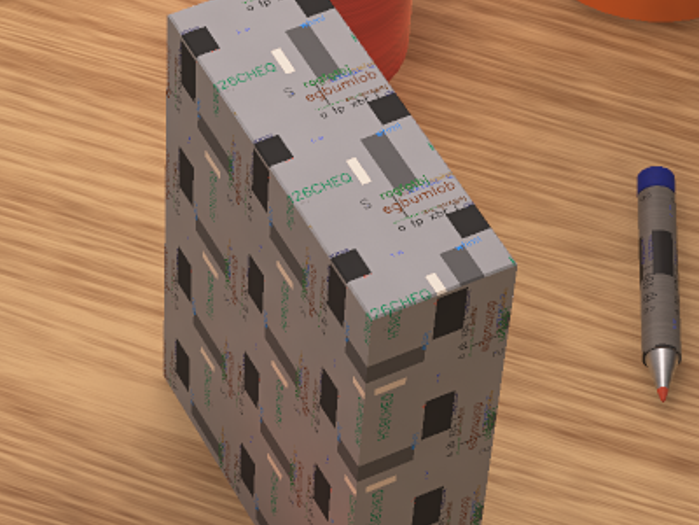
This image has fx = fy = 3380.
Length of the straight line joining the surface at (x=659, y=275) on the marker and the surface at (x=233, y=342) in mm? 216
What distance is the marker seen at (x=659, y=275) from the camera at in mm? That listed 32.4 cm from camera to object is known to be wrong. 1408
